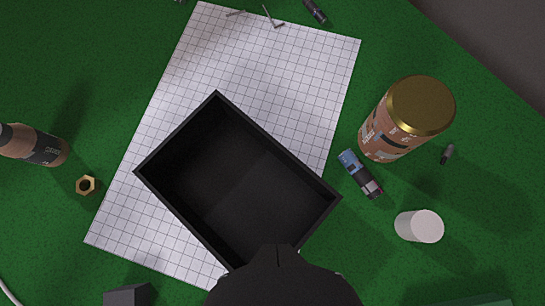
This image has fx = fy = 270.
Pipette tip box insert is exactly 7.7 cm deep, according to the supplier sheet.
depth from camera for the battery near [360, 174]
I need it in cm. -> 34.7 cm
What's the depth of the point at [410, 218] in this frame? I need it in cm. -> 30.9 cm
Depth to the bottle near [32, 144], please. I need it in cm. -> 34.2 cm
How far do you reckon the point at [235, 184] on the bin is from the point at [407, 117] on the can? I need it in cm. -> 22.4 cm
